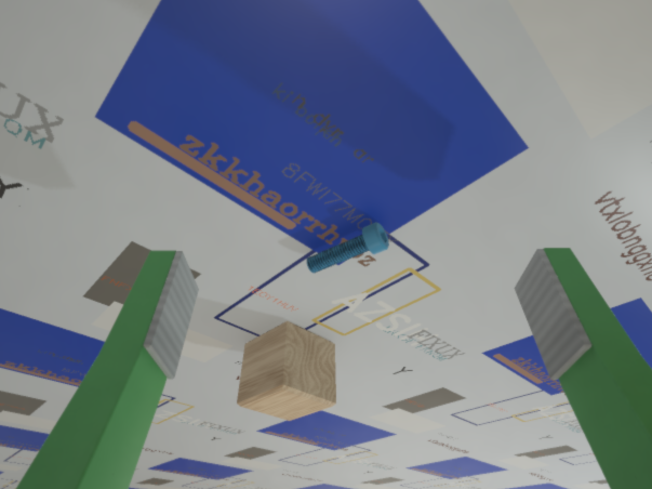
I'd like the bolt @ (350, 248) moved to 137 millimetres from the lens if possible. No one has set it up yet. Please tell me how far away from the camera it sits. In camera coordinates, the bolt @ (350, 248) has a depth of 124 millimetres.
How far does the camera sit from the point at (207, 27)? Relative to the camera, the point at (207, 27) sits at a depth of 80 millimetres.
